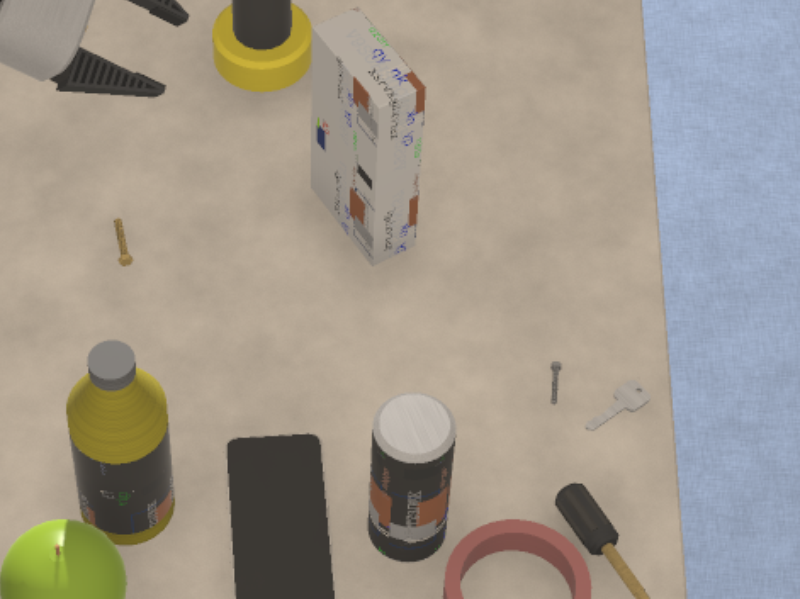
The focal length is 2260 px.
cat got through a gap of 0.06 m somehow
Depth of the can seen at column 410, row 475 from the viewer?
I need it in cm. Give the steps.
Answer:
True span: about 5.1 cm
Opposite edges: (371, 473), (450, 481)
Apparent span = sqrt((450 - 371)^2 + (481 - 473)^2) = 79 px
Distance = focal length * true span / apparent span = 2260 * 5.1 / 79 = 145.9 cm
